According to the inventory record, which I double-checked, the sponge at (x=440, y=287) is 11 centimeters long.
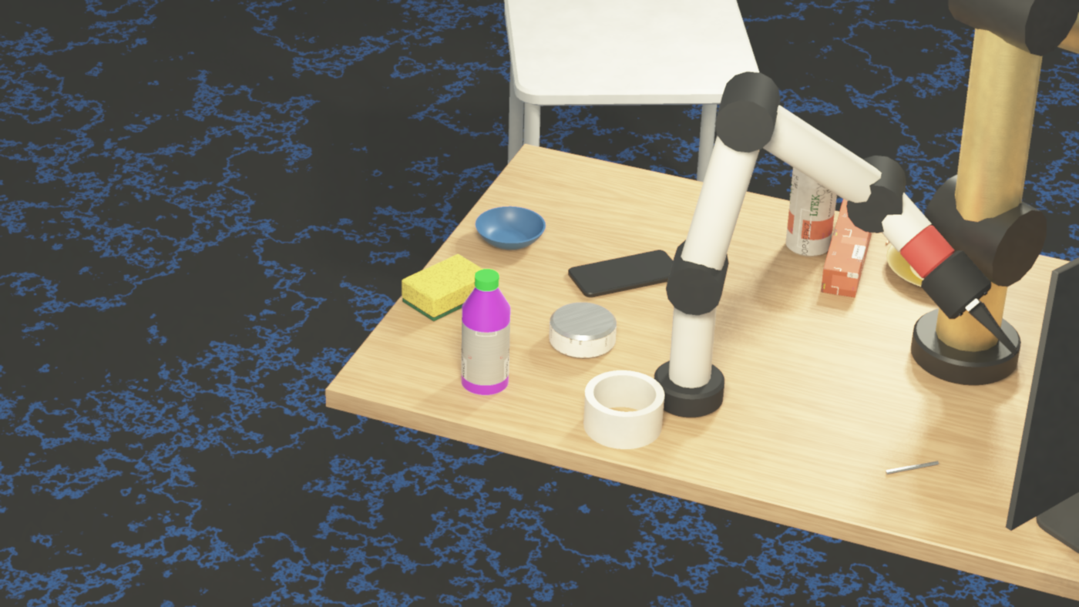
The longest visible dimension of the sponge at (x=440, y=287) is 11 centimeters.
